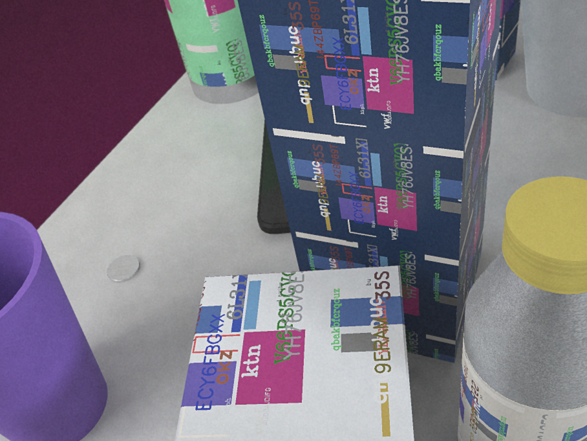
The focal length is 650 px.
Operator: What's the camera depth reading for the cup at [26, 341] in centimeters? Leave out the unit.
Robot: 24.3
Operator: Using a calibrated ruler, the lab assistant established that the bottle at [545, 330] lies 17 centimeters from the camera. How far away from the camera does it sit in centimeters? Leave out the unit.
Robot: 17
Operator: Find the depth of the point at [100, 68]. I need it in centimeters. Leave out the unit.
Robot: 205.2
